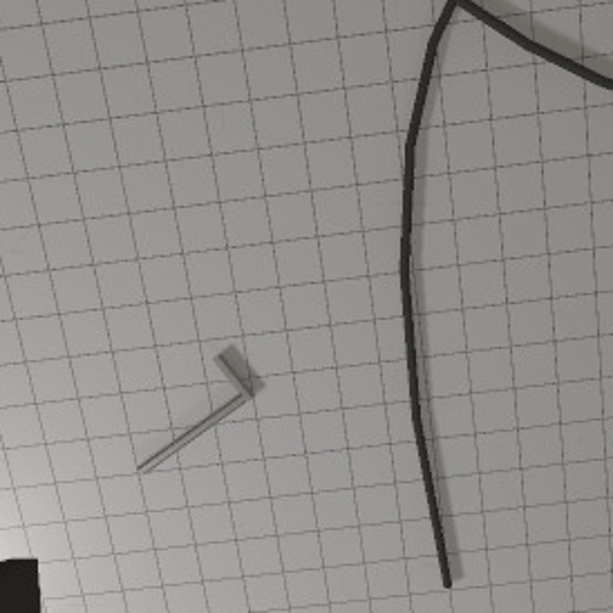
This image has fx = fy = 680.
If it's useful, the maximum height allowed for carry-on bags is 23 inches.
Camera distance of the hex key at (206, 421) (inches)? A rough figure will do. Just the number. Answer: 13
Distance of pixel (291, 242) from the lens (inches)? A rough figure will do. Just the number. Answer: 13
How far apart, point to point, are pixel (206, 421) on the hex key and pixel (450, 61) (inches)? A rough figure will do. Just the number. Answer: 8
